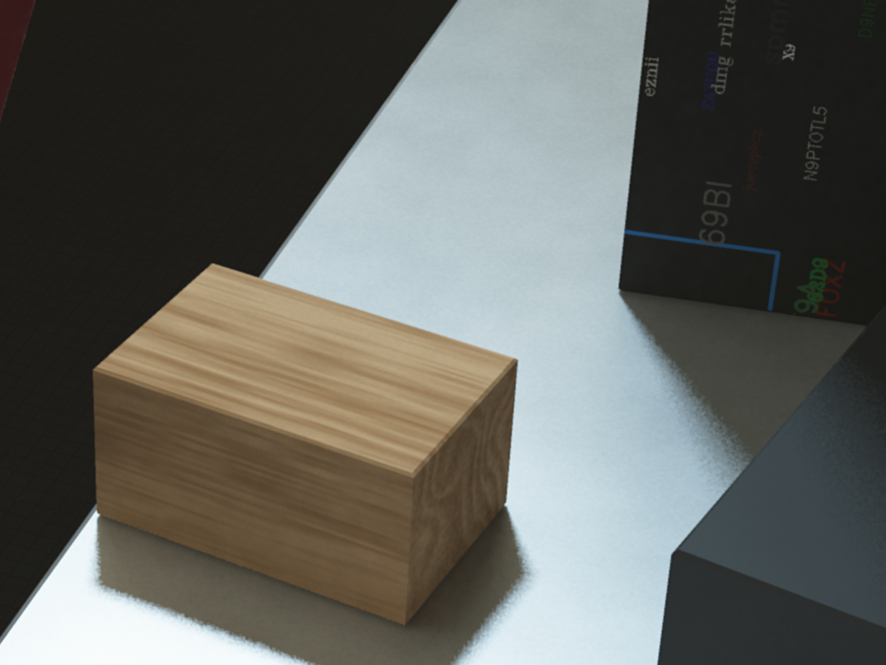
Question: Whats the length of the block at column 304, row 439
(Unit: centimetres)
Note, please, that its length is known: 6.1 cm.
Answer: 6.1 cm

